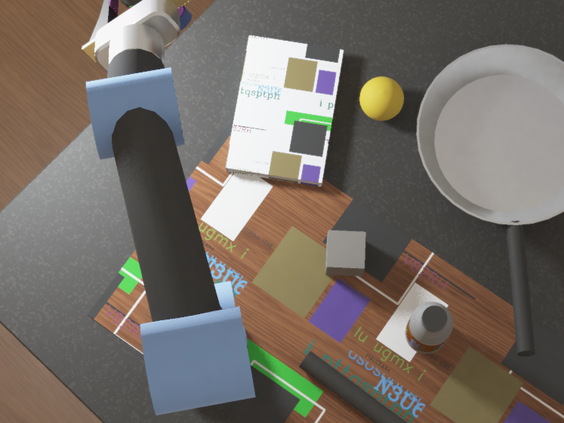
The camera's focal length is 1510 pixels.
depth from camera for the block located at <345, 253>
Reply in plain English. The camera sees the block located at <345, 253> at a depth of 188 centimetres.
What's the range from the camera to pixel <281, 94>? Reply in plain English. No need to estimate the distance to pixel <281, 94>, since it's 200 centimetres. The camera is separated from pixel <281, 94> by 200 centimetres.
